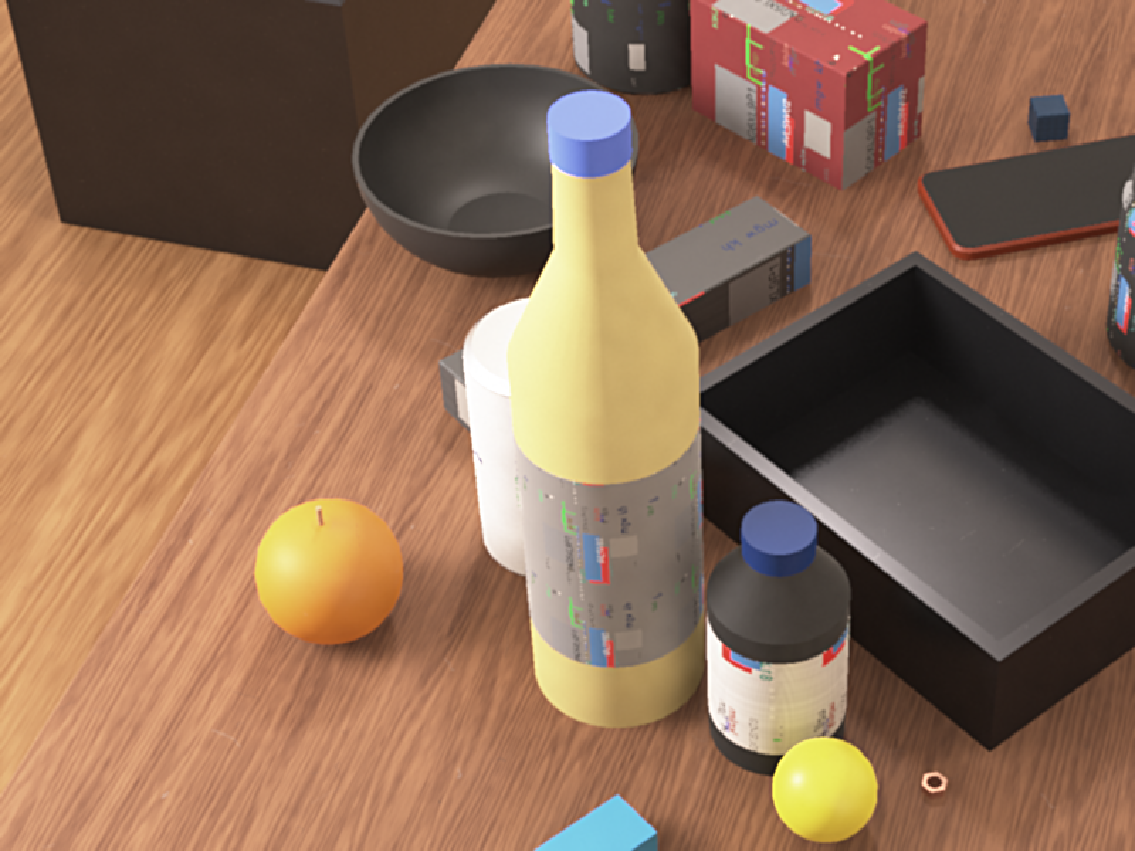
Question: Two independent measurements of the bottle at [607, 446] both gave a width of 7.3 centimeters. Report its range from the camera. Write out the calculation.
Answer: Actual size ~ 7.3 cm (from the question)
Edges: (513, 417), (698, 401)
Size in pixels = sqrt((698 - 513)**2 + (417 - 401)**2) = 186 px
Focal length ~ 2440 px
Distance = focal length * actual size / size in pixels = 2440 * 7.3 / 186 = 95.8 cm
